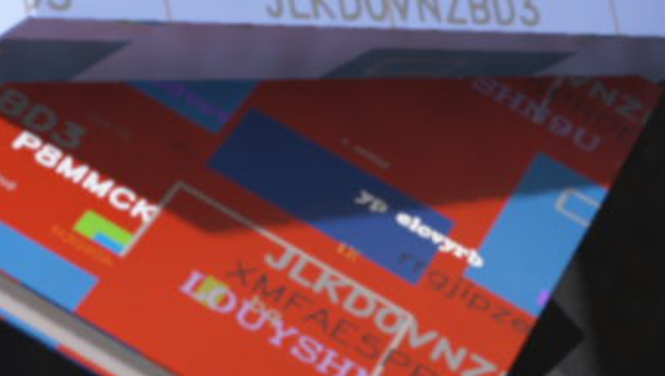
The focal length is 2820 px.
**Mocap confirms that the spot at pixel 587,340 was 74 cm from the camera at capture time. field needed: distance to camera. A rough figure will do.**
74 cm

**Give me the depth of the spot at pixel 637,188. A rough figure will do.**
69 cm

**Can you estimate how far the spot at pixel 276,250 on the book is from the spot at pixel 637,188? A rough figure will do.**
18 cm

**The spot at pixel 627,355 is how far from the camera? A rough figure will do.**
72 cm

